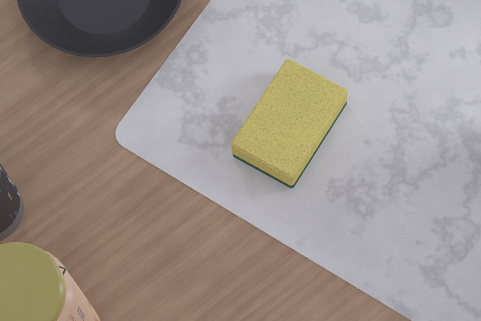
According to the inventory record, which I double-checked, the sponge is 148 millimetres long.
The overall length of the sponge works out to 148 millimetres.
